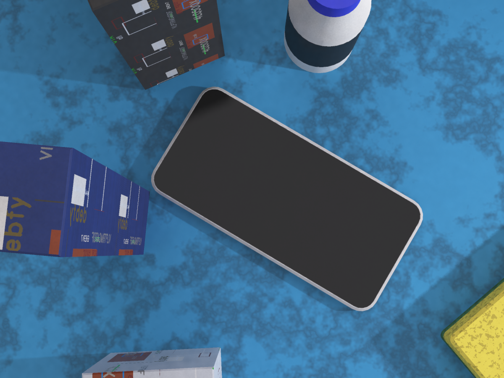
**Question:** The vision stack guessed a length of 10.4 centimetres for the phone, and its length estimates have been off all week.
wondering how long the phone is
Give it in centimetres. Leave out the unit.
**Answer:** 15.8

